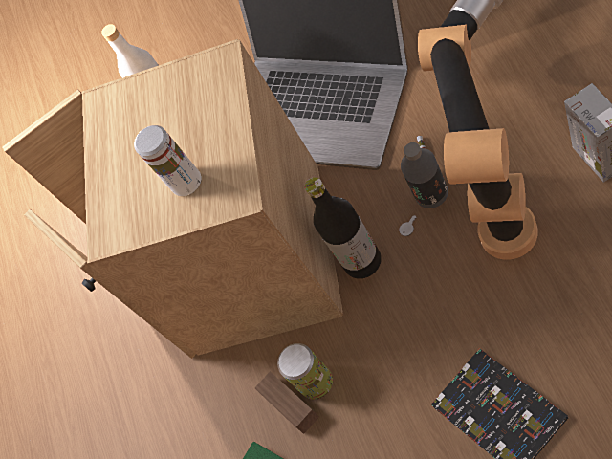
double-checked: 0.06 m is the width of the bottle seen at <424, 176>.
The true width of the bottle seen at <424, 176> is 0.06 m.
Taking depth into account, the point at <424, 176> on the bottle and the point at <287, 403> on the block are 0.46 m apart.
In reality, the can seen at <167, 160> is 0.05 m wide.
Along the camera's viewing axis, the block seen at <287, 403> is 1.72 m out.
